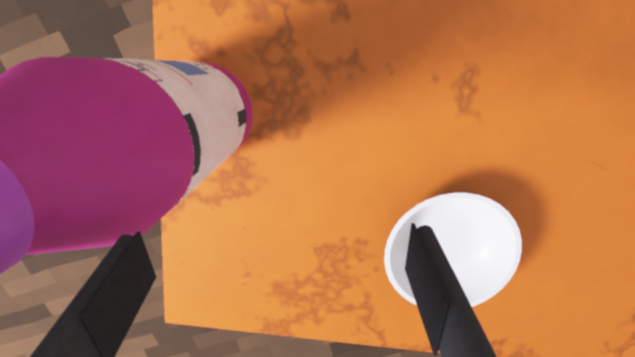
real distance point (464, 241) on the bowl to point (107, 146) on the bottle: 20 centimeters.
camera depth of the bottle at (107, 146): 7.9 centimeters.
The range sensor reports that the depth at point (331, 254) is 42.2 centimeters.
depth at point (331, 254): 42.2 centimeters.
